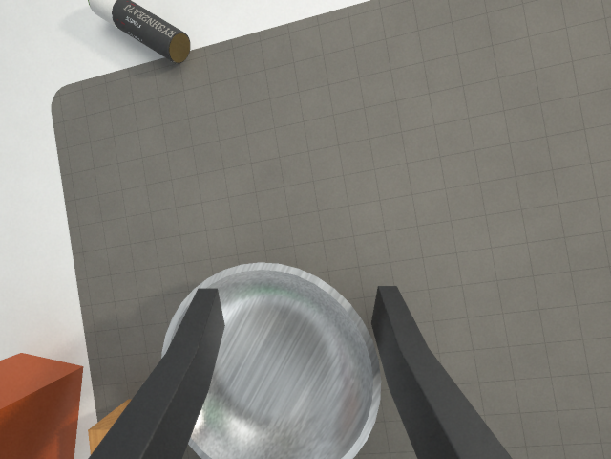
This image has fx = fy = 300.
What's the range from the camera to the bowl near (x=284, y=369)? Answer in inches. 5.4 inches
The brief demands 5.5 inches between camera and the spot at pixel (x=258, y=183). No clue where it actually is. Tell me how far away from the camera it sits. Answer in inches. 5.6 inches
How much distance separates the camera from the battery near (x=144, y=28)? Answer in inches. 5.3 inches
